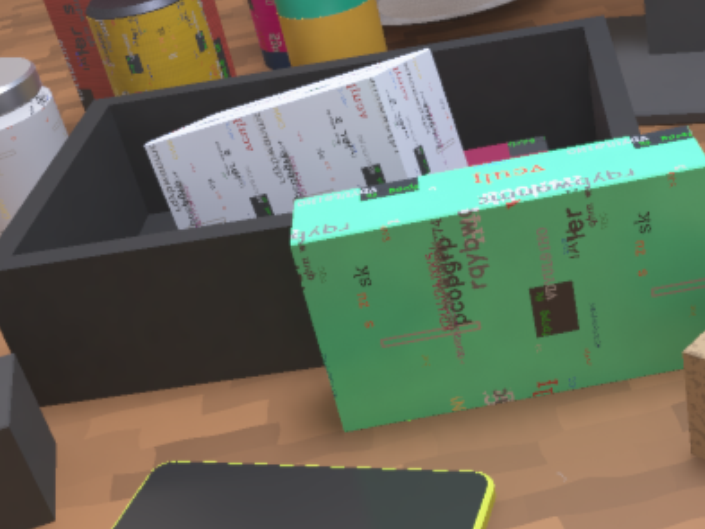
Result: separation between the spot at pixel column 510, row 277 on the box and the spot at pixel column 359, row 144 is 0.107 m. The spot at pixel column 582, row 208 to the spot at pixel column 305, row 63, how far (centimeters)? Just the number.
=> 25.8
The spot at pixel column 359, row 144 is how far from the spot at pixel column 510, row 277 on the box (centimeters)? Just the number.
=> 10.7
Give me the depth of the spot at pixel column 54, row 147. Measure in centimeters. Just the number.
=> 63.2
